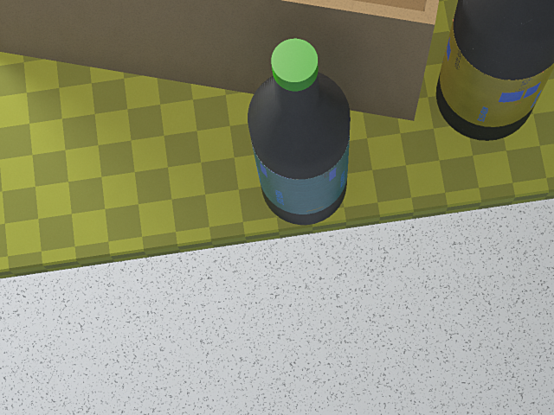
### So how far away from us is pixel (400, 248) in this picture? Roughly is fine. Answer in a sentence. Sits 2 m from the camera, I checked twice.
In camera coordinates, pixel (400, 248) has a depth of 2 m.

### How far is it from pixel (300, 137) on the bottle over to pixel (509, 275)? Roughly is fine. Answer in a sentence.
A straight line from pixel (300, 137) on the bottle to pixel (509, 275) would be 1.2 m long.

